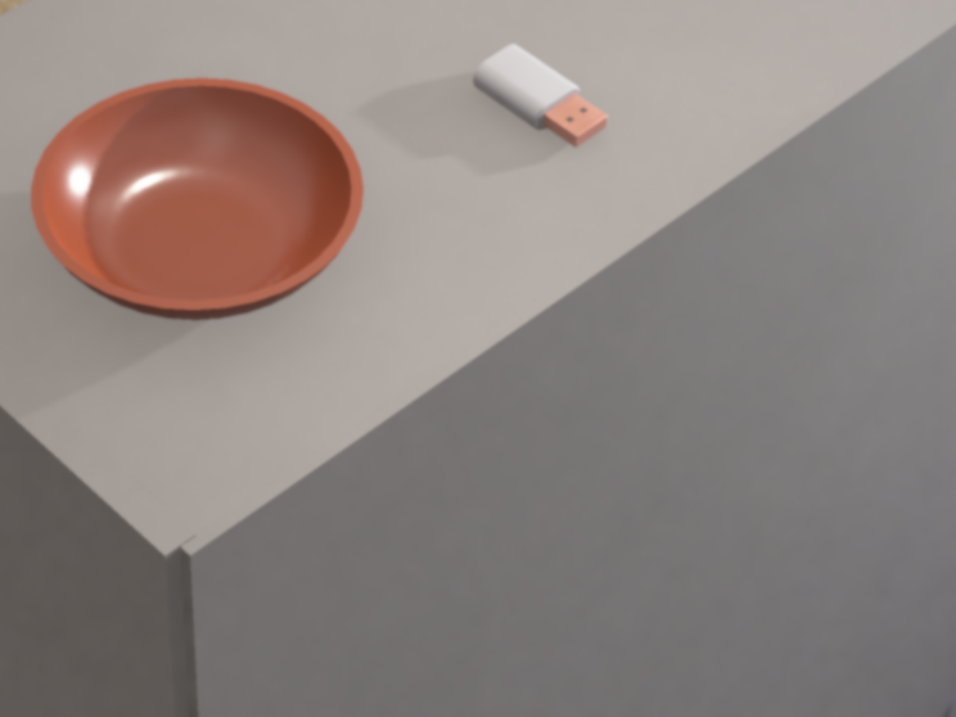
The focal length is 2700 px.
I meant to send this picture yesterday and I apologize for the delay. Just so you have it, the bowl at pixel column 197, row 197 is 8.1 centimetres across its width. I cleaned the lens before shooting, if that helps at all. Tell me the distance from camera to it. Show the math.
Physical span ~ 8.1 cm (from the question)
Opposite edges: (31, 198), (361, 198)
Apparent span = 361 - 31 = 330 px
Depth = focal length * physical span / apparent span = 2700 * 8.1 / 330 = 66.3 cm
